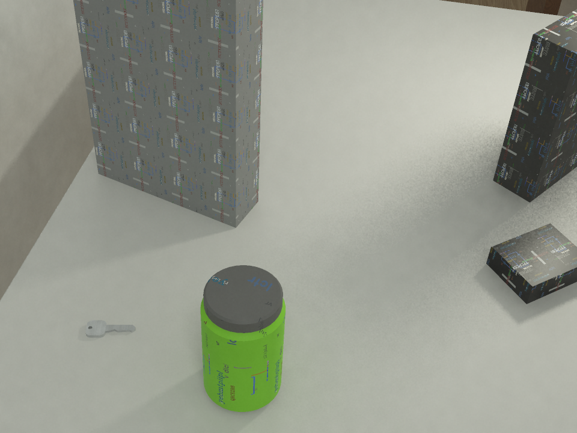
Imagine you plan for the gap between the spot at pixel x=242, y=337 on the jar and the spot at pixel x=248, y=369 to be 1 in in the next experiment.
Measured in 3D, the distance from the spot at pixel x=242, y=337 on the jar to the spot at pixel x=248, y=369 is 1.7 in.
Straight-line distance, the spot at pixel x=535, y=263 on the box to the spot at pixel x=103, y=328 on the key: 18.2 in.
